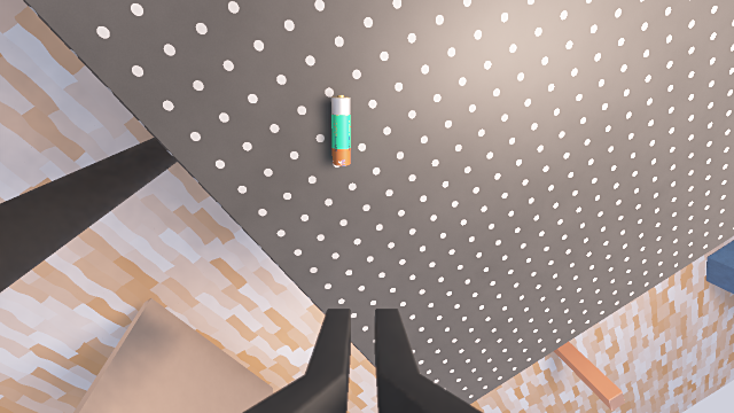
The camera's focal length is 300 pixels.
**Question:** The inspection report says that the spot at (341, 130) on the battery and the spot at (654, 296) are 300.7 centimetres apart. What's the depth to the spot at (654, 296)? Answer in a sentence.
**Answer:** It's 219.9 centimetres away.

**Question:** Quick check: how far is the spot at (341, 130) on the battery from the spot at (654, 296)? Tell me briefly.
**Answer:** Straight line: 300.7 centimetres.

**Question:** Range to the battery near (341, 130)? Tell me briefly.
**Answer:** Depth: 24 centimetres.

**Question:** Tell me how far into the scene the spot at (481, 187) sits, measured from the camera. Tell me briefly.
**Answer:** 31.3 centimetres from the camera.

